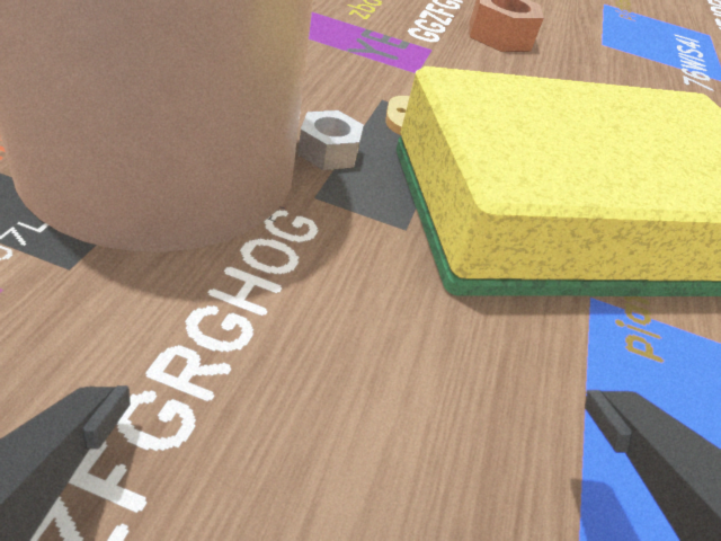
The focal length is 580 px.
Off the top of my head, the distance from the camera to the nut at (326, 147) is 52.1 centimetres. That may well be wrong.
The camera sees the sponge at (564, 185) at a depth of 15 centimetres.
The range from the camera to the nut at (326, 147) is 18.5 centimetres.
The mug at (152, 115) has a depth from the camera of 12.5 centimetres.
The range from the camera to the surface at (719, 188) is 16.3 centimetres.
